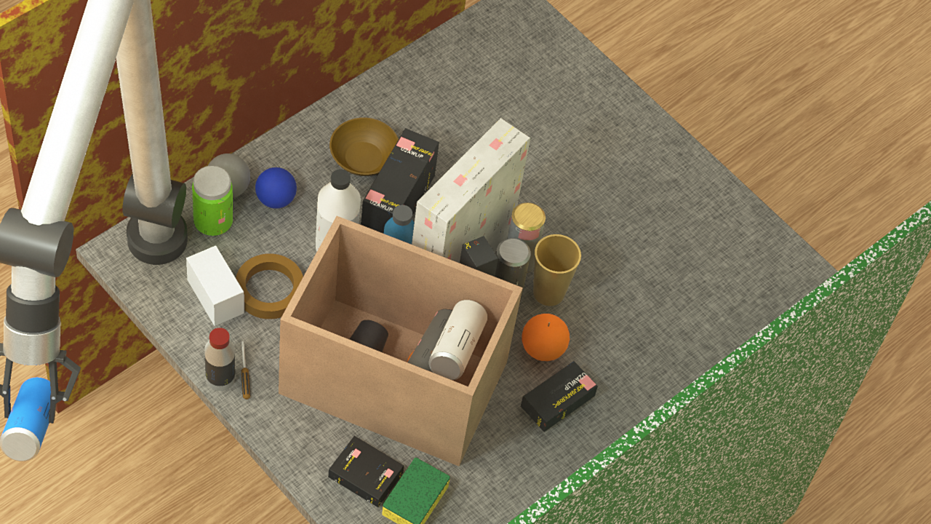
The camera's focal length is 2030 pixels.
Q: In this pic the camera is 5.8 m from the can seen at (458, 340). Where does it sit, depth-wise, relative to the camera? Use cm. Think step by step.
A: Depth = 580.0 cm (given)
So the depth is 580.0 cm.
